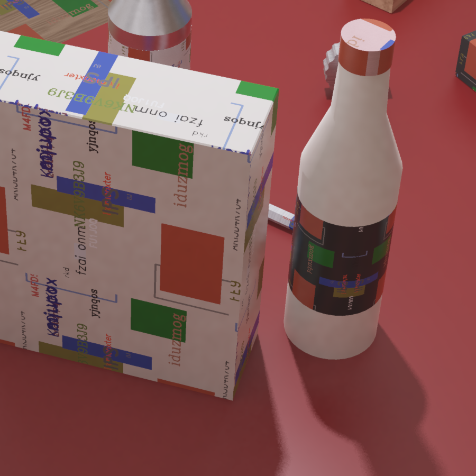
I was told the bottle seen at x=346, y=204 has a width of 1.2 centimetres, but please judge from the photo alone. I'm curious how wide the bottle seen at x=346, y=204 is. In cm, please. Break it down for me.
Depth ≈ 94.7 cm
Endpoints: (298, 181), (397, 196)
Size in the image = √((397 - 298)² + (196 - 181)²) = 100 px
Focal length ≈ 1620 px
Physical size = depth · size in the image / focal length = 94.7 · 100 / 1620 = 5.8 cm
